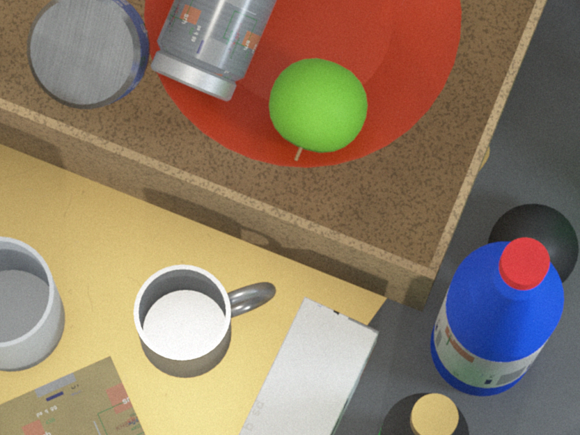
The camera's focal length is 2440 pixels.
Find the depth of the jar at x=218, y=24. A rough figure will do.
The camera is 1.7 m from the jar at x=218, y=24.
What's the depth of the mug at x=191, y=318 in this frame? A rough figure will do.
Estimated at 1.8 m.
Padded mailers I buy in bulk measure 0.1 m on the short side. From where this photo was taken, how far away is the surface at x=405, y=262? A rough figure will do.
Around 1.7 m.
